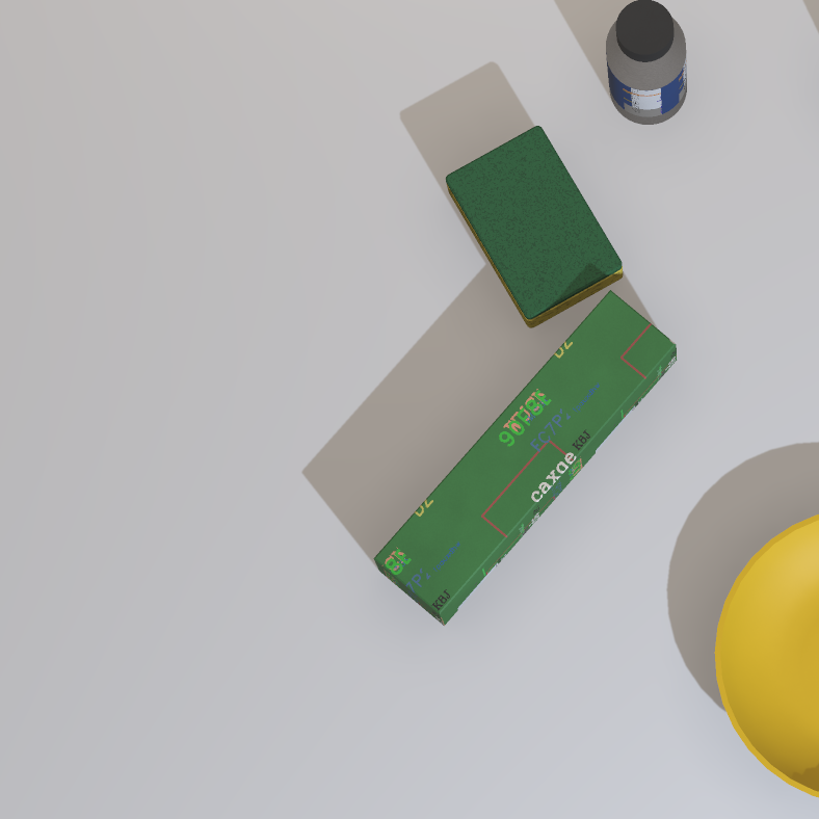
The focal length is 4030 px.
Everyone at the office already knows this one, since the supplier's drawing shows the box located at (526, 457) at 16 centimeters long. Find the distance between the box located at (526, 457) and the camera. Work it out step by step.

Physical span = 16.0 cm (as stated)
Endpoints: (407, 594), (646, 320)
Span in pixels = √((646 − 407)² + (594 − 320)²) = 364 px
Depth = focal length × physical span ÷ span in pixels = 4030 × 16.0 ÷ 364 = 177.1 cm
